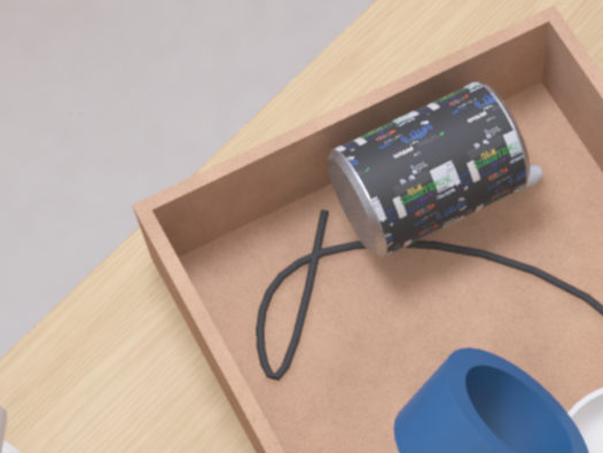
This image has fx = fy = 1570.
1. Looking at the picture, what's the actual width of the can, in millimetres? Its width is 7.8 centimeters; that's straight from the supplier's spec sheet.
78
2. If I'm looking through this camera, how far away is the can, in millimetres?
1034
